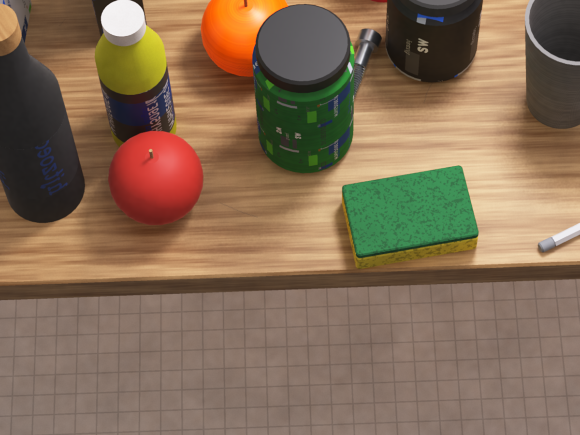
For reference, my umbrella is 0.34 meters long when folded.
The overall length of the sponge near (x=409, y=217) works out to 0.1 meters.
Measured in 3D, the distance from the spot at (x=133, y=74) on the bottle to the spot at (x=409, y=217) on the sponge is 0.2 meters.
